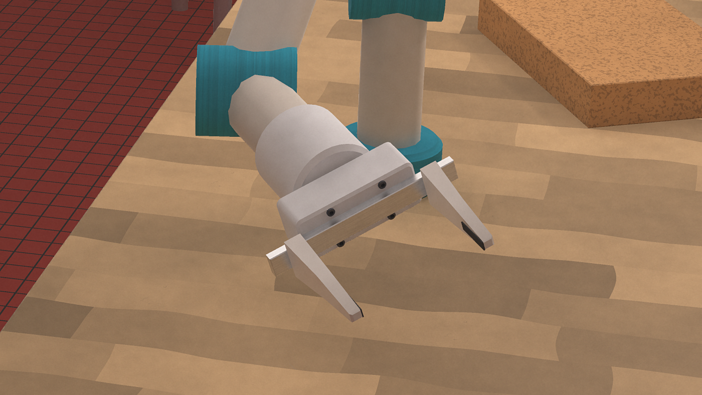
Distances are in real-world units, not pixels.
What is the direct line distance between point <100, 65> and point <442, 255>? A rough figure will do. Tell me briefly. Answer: Point <100, 65> and point <442, 255> are 2.2 metres apart.
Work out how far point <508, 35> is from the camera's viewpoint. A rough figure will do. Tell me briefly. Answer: The distance between the lens and point <508, 35> is 1.8 metres.
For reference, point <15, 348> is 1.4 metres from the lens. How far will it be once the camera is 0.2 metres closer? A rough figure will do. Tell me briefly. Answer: That comes to 1.2 metres.
